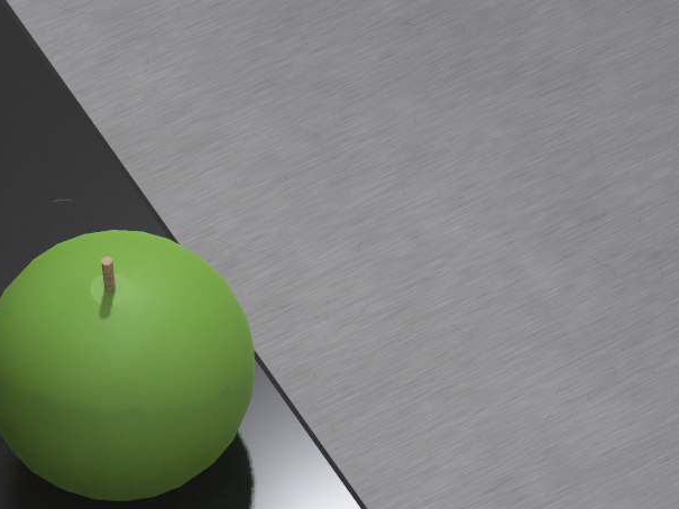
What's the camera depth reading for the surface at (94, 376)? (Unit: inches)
30.2
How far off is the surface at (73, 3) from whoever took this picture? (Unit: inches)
80.7
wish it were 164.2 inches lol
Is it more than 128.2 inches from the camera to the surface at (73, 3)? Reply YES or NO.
NO
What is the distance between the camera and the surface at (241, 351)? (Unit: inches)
31
